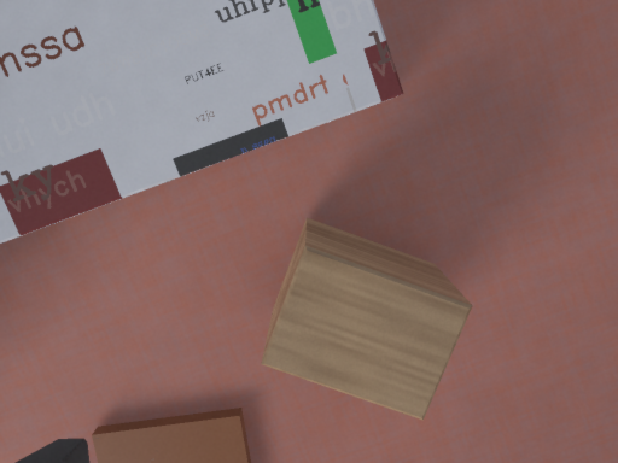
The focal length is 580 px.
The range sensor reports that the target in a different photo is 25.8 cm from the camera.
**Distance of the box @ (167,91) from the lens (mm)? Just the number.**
190

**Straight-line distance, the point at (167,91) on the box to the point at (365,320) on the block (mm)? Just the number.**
102

